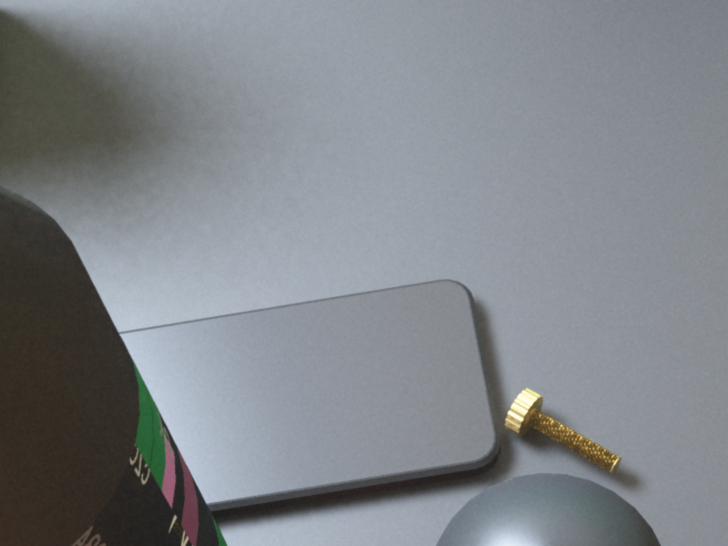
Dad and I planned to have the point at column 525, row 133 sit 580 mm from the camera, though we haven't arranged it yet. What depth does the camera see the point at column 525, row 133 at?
506 mm
